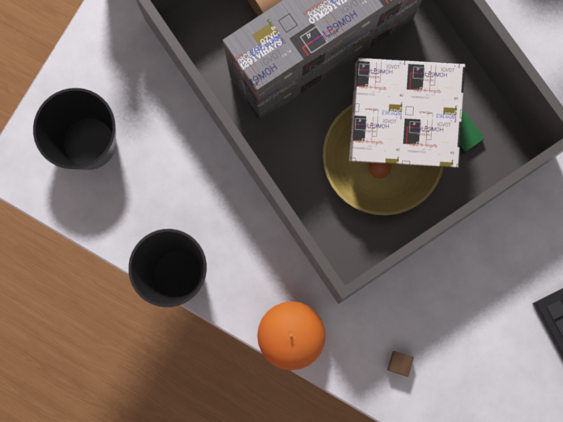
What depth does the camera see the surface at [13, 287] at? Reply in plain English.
Roughly 1.823 meters from the viewpoint.

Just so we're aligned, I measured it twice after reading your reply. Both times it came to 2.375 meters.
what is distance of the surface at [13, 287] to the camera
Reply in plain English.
No need to estimate: it's 2.375 meters.

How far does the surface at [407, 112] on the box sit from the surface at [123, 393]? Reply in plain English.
Straight line: 1.203 meters.

